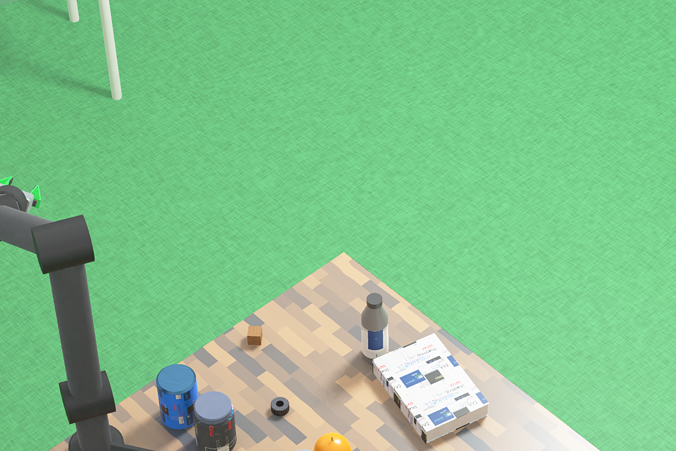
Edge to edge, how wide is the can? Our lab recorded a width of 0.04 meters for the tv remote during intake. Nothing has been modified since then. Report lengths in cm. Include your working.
Depth ~ 340.6 cm
Edge pixels: (158, 399), (197, 394)
Apparent size = sqrt((197 - 158)**2 + (399 - 394)**2) = 39 px
Focal length ~ 1850 px
Physical size = depth * apparent size / focal length = 340.6 * 39 / 1850 = 7.2 cm
